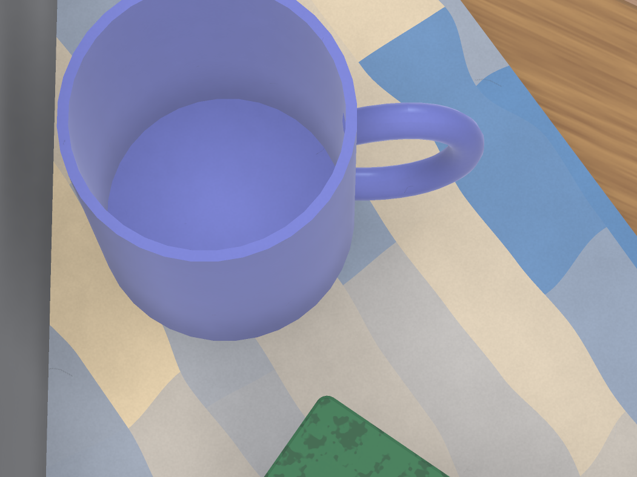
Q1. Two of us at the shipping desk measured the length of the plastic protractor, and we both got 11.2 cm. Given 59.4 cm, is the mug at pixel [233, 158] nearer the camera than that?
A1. Nope

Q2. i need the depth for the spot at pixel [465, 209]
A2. Approximately 71.8 cm

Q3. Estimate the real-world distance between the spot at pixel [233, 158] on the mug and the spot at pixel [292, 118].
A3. Approximately 2.2 cm

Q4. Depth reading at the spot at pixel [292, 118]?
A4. Approximately 72.1 cm

